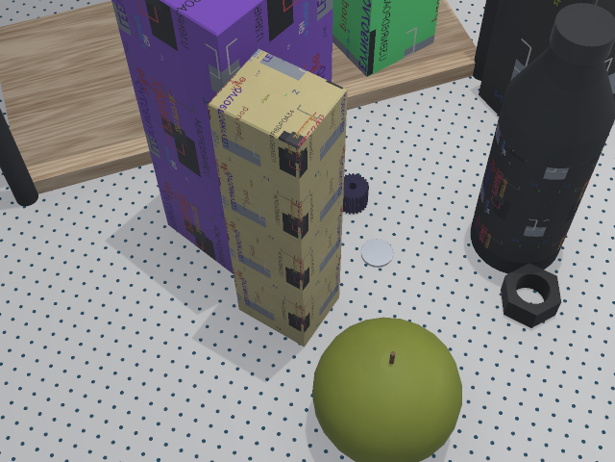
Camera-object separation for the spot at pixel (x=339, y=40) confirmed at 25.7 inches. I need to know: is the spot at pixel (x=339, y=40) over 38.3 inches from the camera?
No
